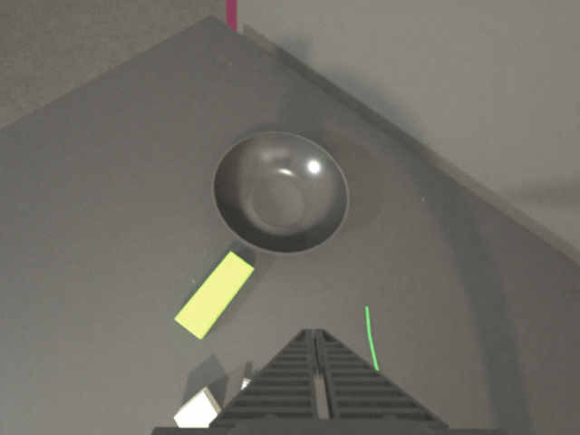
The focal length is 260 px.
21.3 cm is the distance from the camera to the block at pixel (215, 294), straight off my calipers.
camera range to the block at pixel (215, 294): 21.3 cm
